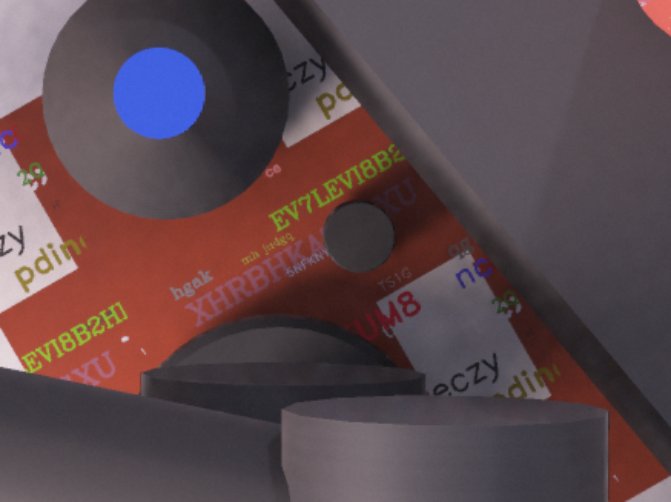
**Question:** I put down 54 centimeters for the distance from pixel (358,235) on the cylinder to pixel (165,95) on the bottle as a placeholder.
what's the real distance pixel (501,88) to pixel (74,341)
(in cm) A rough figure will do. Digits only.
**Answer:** 36

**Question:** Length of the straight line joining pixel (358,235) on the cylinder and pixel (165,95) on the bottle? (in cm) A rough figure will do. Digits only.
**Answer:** 29

